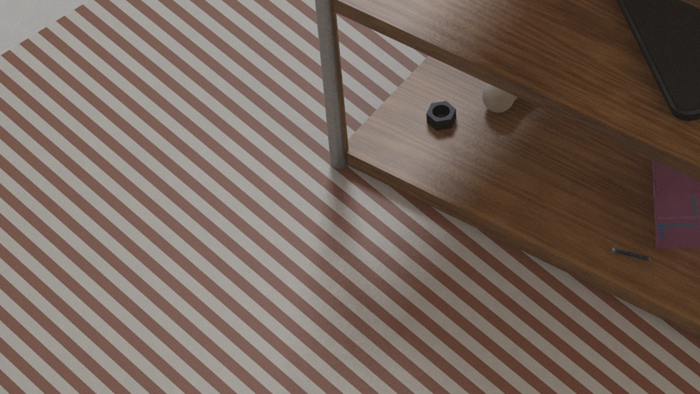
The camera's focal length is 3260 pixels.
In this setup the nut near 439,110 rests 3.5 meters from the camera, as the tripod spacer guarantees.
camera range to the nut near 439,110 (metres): 3.5
